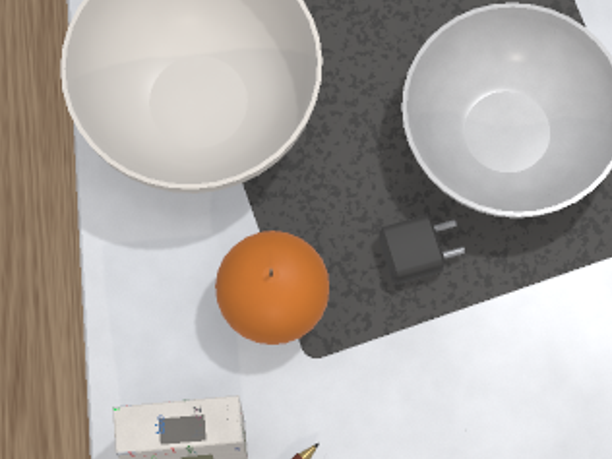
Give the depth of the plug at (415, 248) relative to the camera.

106.5 centimetres

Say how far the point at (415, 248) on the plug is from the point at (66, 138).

94.8 centimetres

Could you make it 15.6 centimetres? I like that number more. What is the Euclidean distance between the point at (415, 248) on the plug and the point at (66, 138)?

94.8 centimetres

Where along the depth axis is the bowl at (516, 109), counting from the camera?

111.1 centimetres

